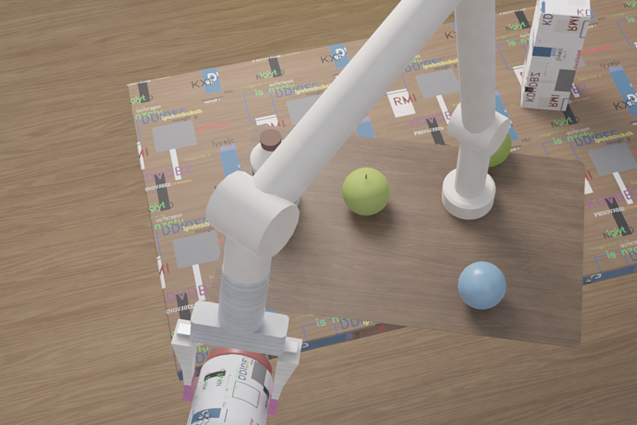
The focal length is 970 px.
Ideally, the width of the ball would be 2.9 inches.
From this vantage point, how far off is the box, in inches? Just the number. 58
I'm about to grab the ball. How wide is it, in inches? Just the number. 2.6
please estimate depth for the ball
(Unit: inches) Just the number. 52.4
